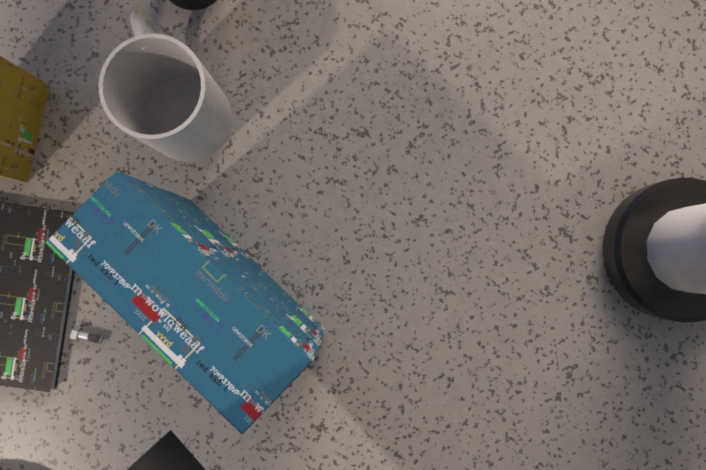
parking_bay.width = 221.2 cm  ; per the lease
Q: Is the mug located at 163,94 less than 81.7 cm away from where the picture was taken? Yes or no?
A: Yes.
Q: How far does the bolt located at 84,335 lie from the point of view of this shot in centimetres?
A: 60.1 cm.
